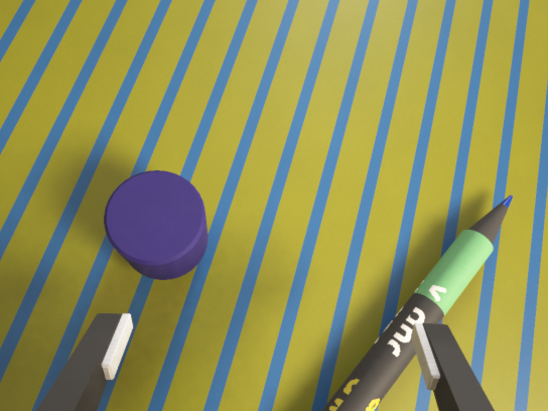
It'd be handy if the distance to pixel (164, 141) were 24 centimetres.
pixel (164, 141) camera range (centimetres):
17.4
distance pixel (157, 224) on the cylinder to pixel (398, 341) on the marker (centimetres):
8.4
